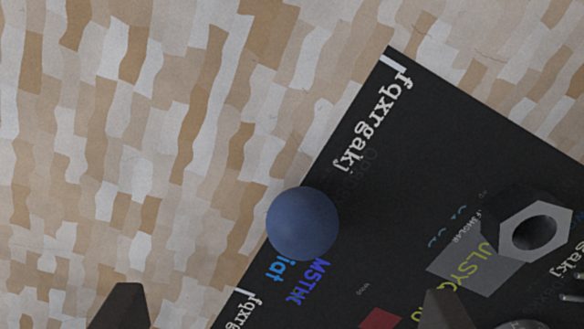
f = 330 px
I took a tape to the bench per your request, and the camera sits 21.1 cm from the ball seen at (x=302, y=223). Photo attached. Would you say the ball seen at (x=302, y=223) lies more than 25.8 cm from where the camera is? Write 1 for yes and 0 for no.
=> 0
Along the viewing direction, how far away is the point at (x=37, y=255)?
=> The camera is 27.8 cm from the point at (x=37, y=255).
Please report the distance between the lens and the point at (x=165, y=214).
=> Depth: 26.3 cm.
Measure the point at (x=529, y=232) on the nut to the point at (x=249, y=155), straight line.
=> It comes to 22.7 cm.
